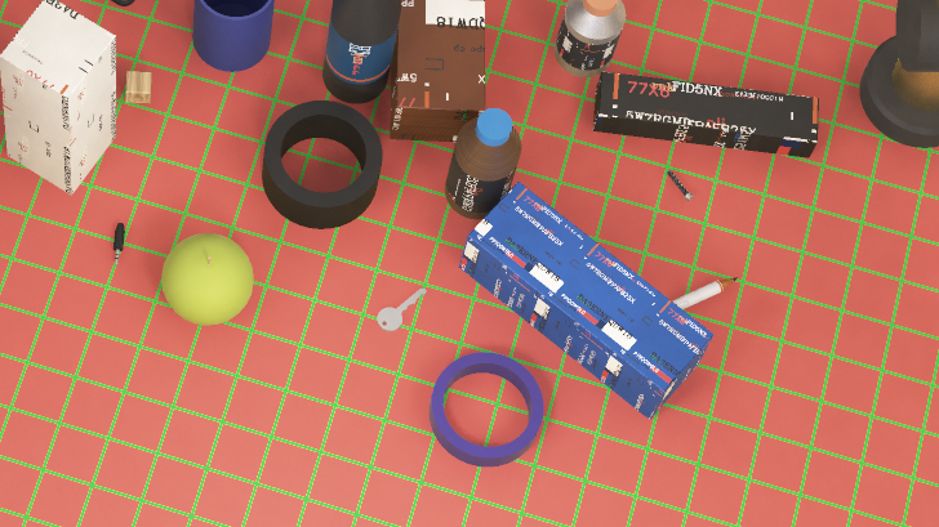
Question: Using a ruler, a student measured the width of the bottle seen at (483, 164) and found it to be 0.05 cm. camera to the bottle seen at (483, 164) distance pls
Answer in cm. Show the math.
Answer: 0.05 cm can't be right, so I'll go by the picture.
Physical size ≈ 5.4 cm
Edge pixels: (453, 155), (514, 171)
Apparent size = √((514 − 453)² + (171 − 155)²) = 63 px
Focal length ≈ 2830 px
Distance from the camera = focal length × physical size ÷ apparent size = 2830 × 5.4 ÷ 63 = 242.6 cm
